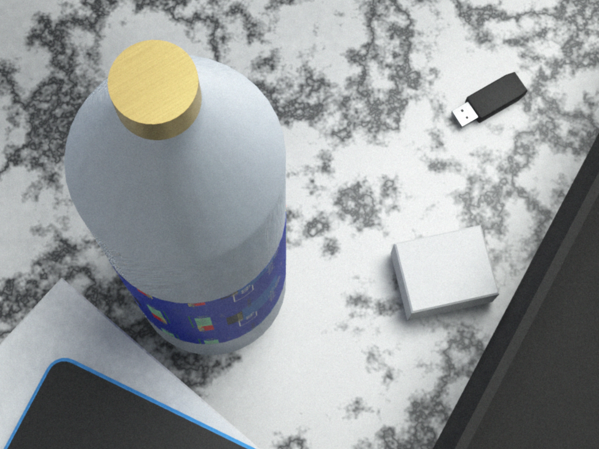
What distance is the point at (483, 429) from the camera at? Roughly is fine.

approximately 0.65m

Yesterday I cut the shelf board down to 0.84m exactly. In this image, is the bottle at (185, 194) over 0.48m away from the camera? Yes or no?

no

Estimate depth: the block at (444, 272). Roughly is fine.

approximately 0.65m

